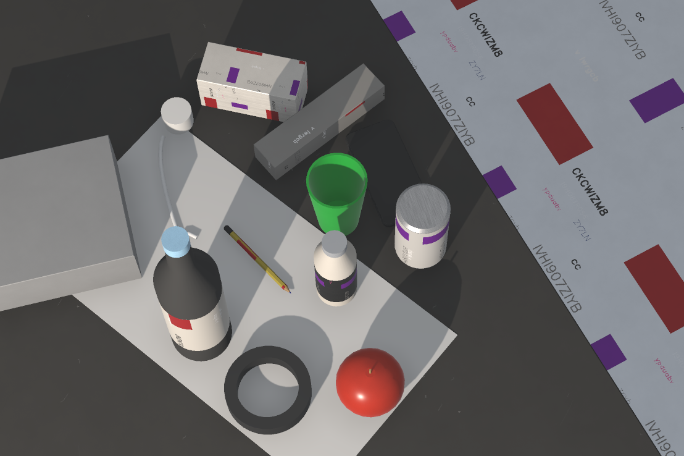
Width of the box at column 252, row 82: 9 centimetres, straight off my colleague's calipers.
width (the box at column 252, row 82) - 9 centimetres.
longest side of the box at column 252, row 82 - 15 centimetres.
